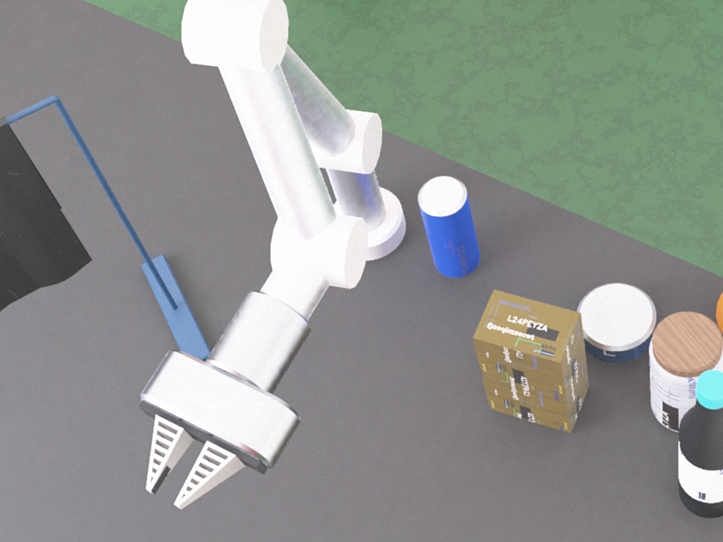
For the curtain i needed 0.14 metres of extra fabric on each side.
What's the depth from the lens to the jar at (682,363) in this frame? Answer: 1.39 metres
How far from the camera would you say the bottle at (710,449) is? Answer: 1.32 metres
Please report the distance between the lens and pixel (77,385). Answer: 1.66 metres
